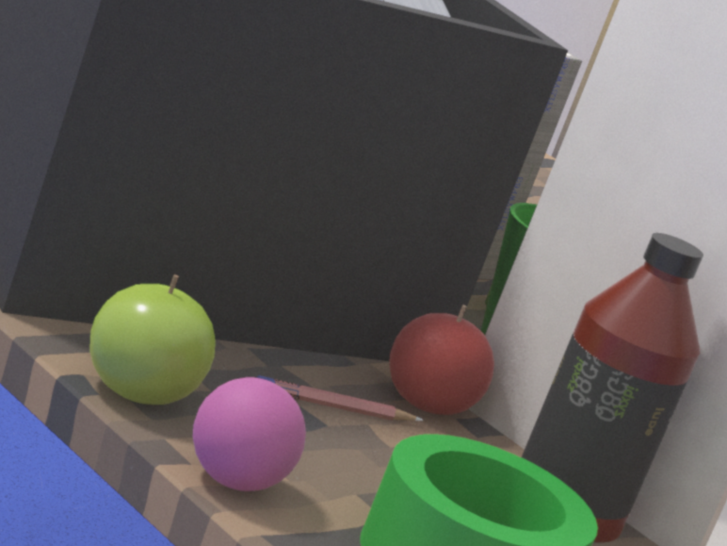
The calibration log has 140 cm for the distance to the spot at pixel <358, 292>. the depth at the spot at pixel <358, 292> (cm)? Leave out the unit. 140
